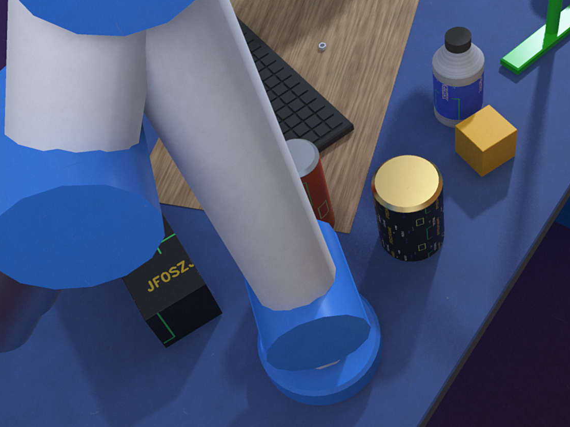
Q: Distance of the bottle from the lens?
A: 89.8 centimetres.
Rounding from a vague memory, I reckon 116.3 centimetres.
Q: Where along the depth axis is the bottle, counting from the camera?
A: The camera is 89.8 centimetres from the bottle.
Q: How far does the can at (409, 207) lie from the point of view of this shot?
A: Close to 78.7 centimetres.
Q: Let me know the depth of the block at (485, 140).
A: About 89.1 centimetres.
